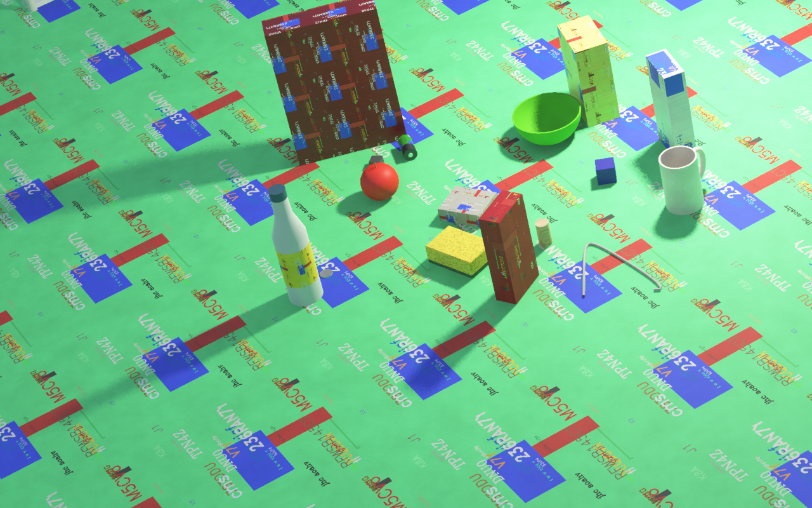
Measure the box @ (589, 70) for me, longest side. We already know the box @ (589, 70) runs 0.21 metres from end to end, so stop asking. 0.21 metres
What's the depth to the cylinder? 4.77 metres
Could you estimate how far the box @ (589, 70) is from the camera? 4.99 metres
